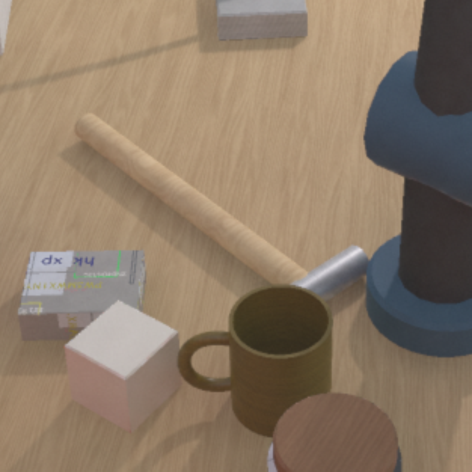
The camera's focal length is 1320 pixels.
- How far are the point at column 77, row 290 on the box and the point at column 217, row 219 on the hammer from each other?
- about 134 mm
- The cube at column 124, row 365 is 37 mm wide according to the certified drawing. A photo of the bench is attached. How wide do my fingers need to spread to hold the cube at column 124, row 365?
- 37 mm
